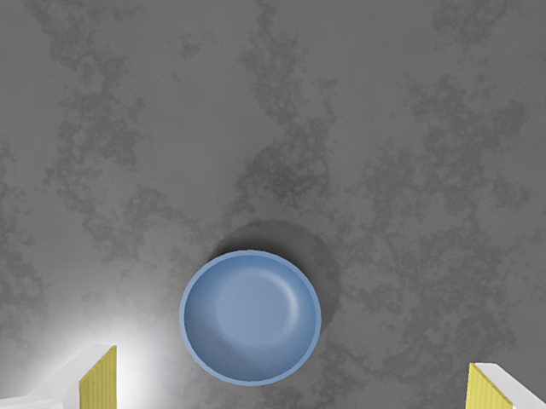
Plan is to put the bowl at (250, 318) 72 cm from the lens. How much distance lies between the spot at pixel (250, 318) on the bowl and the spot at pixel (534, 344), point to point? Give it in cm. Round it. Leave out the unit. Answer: 19
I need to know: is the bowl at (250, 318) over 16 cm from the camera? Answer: yes
